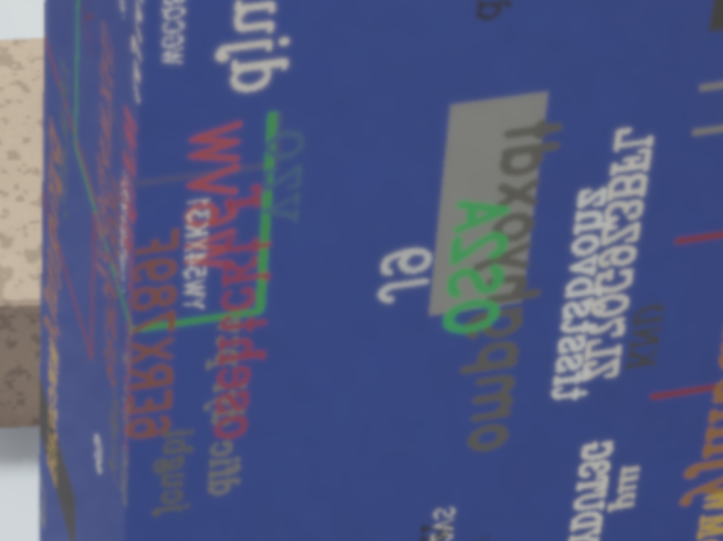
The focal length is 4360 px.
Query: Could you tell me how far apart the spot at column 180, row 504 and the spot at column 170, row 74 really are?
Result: Approximately 7.6 centimeters.
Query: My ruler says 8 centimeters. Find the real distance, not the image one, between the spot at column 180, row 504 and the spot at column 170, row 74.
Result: 8 centimeters.
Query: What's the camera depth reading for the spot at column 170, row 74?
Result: Approximately 52.7 centimeters.
